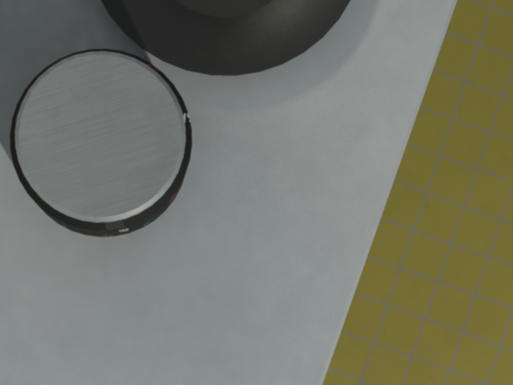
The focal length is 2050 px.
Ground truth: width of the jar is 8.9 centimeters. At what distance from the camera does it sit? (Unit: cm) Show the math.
Physical size = 8.9 cm (given)
Edges: (14, 113), (186, 170)
Apparent size = sqrt((186 - 14)^2 + (170 - 113)^2) = 181 px
Depth = focal length * physical size / apparent size = 2050 * 8.9 / 181 = 100.8 cm
